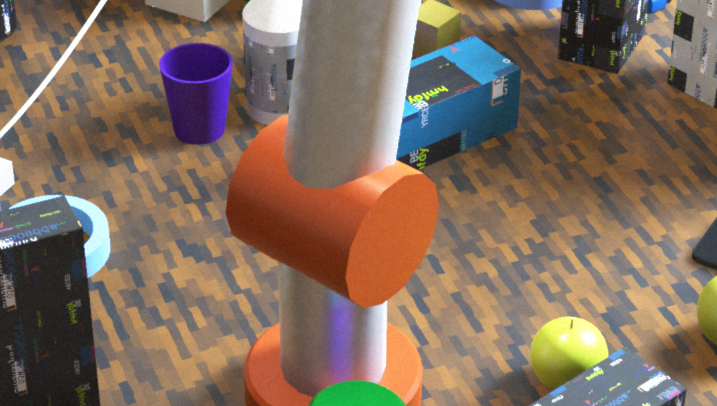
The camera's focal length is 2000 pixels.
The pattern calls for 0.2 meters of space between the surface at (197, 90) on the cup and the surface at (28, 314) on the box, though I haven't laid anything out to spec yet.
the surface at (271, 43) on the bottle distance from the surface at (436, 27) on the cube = 0.2 meters
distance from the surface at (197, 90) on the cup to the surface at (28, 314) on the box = 0.4 meters
